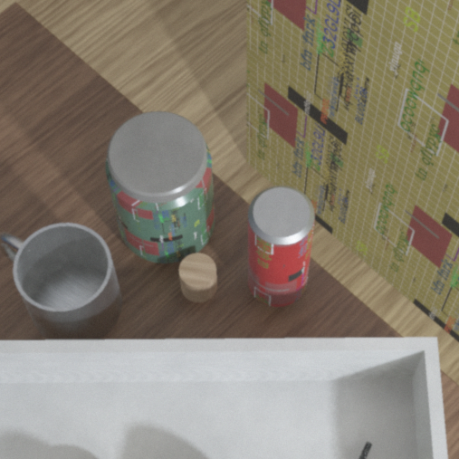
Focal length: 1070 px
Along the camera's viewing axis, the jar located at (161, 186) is 86.5 cm out.
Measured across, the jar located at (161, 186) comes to 8.4 cm.
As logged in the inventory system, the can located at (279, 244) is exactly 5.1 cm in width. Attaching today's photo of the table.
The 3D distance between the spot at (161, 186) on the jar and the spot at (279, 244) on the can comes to 11 cm.
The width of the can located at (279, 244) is 5.1 cm.
